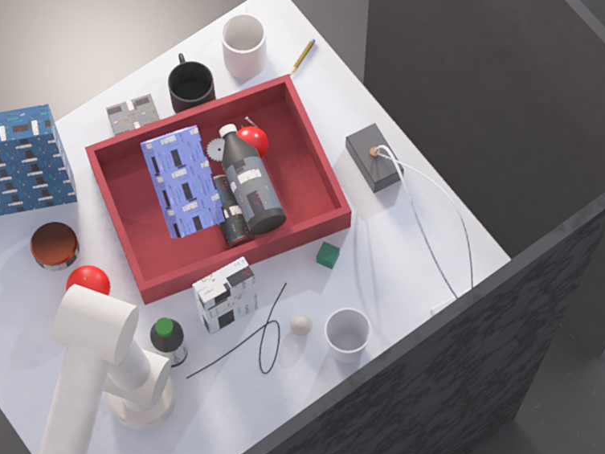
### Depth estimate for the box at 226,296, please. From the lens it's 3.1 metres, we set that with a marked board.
The depth is 3.1 metres.

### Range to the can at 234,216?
The camera is 3.29 metres from the can at 234,216.

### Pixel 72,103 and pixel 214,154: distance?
It comes to 1.2 metres.

